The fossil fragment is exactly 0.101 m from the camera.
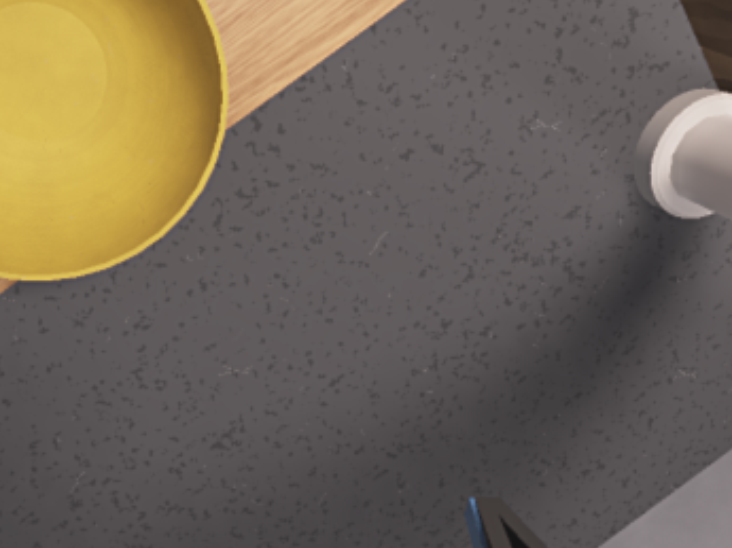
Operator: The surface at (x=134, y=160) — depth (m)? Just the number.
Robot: 0.456
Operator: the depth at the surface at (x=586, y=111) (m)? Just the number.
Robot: 0.578
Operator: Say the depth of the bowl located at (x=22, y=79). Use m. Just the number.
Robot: 0.433
